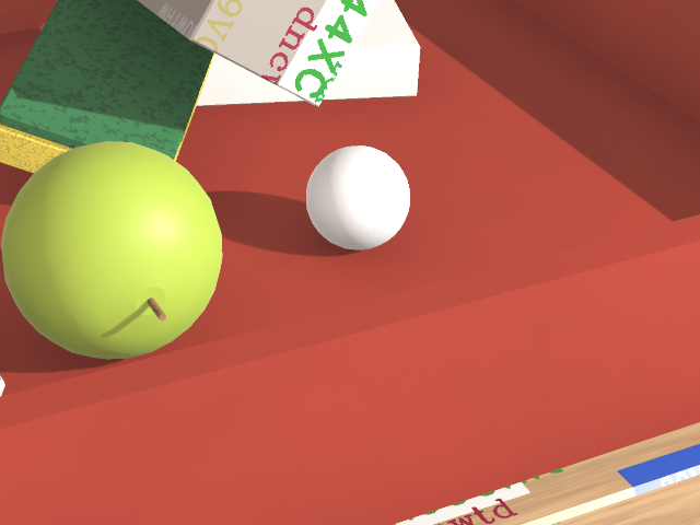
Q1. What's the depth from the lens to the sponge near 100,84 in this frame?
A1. It's roughly 60 cm from the lens.

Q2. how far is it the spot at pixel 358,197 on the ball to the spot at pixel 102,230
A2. About 12 cm, straight-line.

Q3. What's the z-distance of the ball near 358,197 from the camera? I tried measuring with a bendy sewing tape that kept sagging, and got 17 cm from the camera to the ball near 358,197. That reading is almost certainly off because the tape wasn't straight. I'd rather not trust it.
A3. That's 56 cm.

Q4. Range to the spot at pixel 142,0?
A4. I'd say 57 cm.

